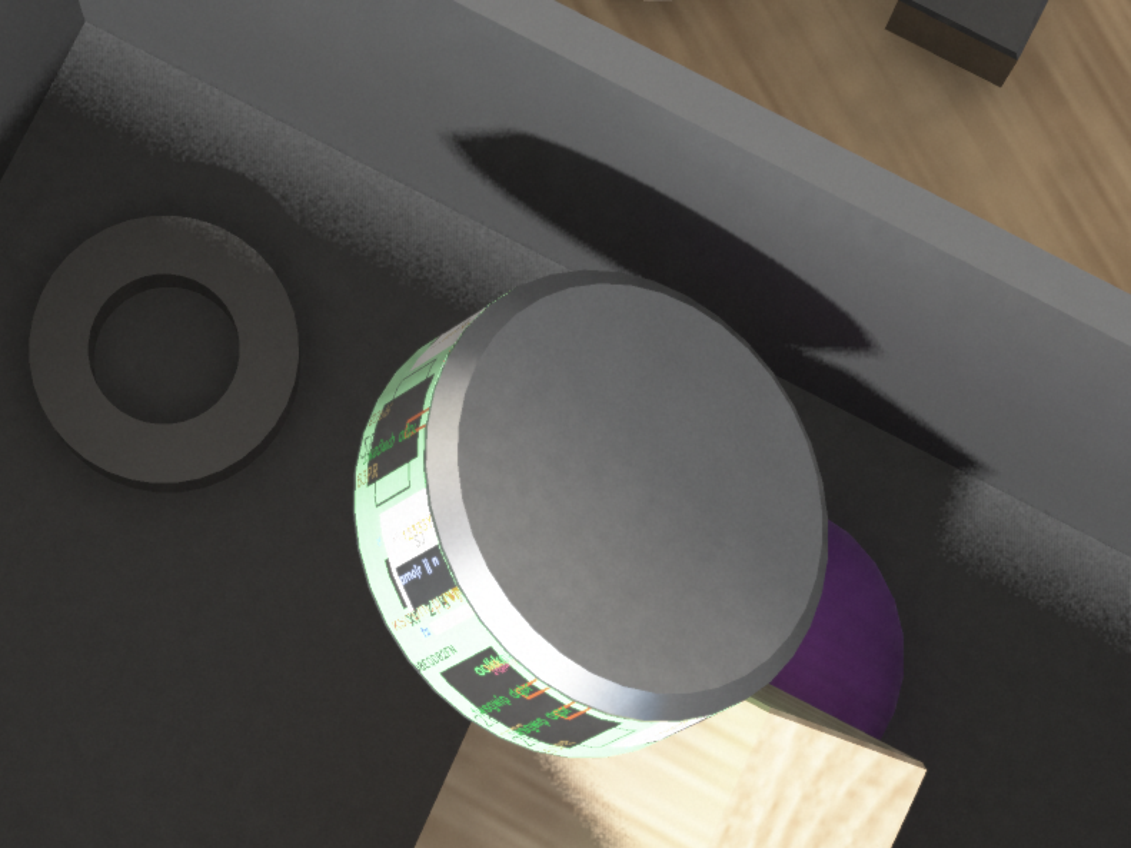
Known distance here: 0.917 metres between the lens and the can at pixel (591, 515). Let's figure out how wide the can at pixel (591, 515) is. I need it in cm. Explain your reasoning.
Depth: about 91.7 cm (as stated)
Endpoints: (396, 642), (786, 395)
Apparent size = sqrt((786 - 396)^2 + (642 - 395)^2) = 462 px
Focal length: about 5060 px
Real size = depth * apparent size / focal length = 91.7 * 462 / 5060 = 8.4 cm
